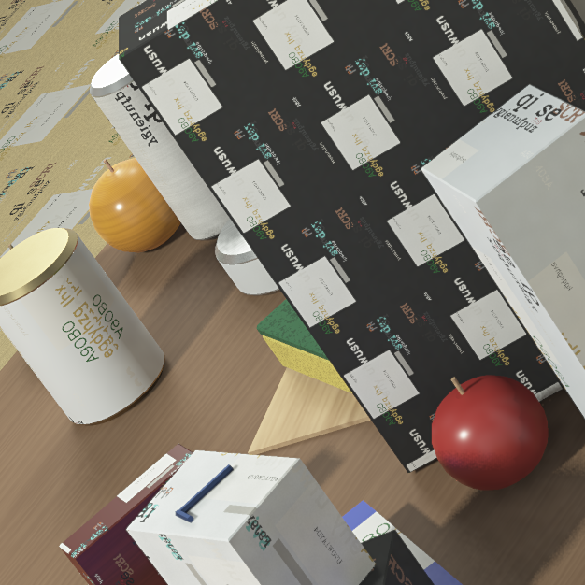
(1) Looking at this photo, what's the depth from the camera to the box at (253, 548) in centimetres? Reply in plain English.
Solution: Along the camera's viewing axis, the box at (253, 548) is 142 centimetres out.
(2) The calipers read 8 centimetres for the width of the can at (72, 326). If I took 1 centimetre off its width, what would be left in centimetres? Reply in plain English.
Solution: It works out to 7 centimetres.
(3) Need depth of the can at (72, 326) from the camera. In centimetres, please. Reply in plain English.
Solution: Along the camera's viewing axis, the can at (72, 326) is 206 centimetres out.
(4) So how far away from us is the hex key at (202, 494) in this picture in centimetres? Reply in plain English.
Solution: The hex key at (202, 494) sits 160 centimetres from the camera.
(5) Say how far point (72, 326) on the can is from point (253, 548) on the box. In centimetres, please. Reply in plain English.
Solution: The 3D distance between point (72, 326) on the can and point (253, 548) on the box comes to 53 centimetres.
